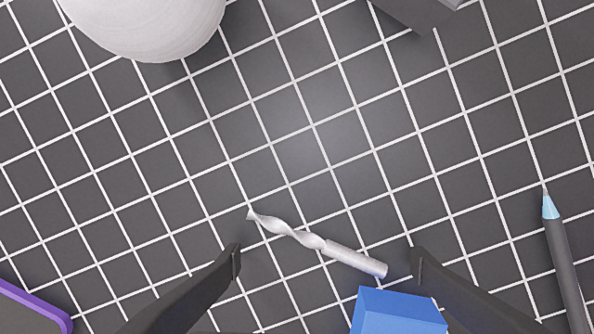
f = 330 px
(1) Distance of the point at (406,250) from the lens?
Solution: 7.1 inches
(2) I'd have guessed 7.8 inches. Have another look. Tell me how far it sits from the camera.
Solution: 7.1 inches
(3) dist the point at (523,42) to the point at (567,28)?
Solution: 0.8 inches
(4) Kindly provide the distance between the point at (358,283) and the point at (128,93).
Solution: 6.5 inches
